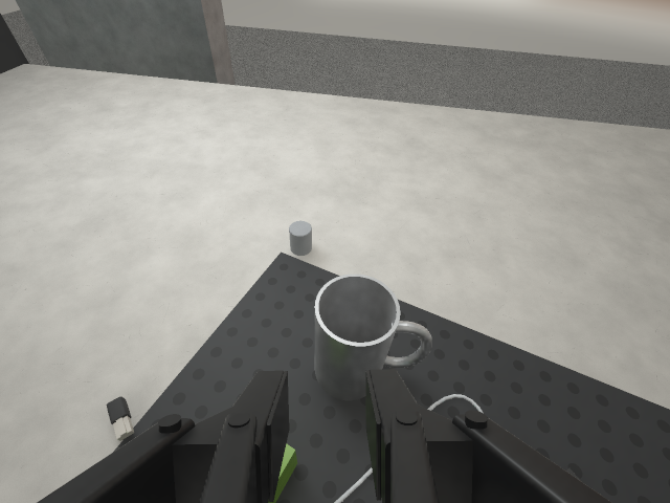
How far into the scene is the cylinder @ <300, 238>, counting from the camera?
It's about 424 mm away.
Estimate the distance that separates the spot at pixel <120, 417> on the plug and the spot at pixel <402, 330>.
I'd say 258 mm.
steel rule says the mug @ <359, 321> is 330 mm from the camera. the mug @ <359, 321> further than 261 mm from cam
yes
